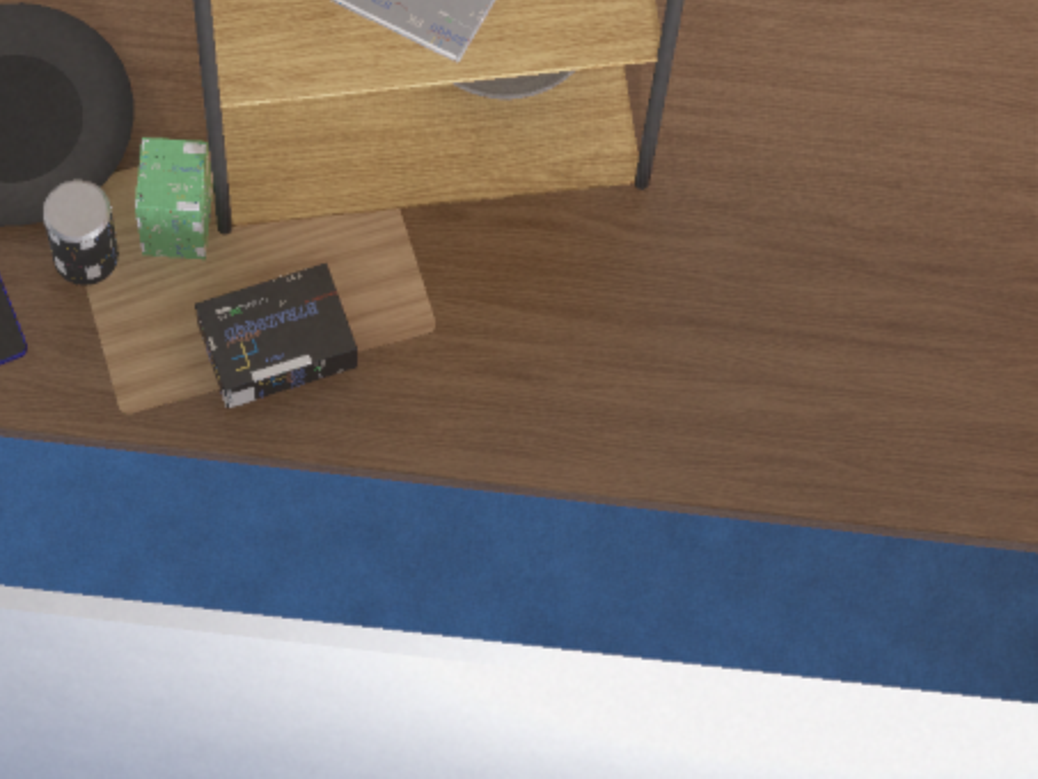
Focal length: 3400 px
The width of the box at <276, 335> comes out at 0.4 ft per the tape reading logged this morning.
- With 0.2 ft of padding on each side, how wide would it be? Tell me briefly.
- That comes to 0.8 ft.
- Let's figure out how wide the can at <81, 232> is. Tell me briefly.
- 0.2 ft wide.
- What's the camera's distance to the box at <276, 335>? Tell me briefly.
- The depth is 9.5 ft.
